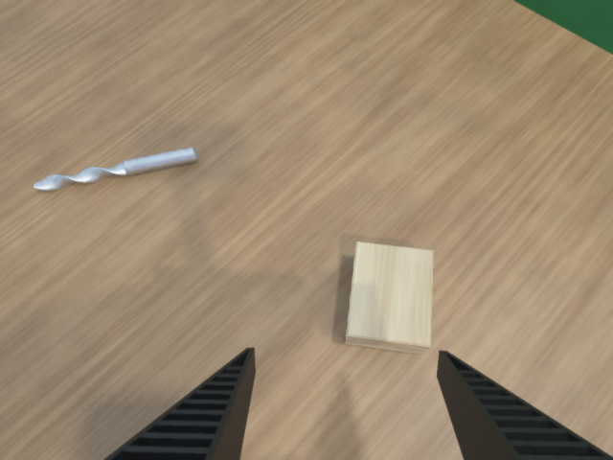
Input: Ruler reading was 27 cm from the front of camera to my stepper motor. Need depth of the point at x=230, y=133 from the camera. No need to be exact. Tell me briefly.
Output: The depth is 31 cm.
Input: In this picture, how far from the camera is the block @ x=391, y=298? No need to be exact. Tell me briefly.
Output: It's 23 cm away.
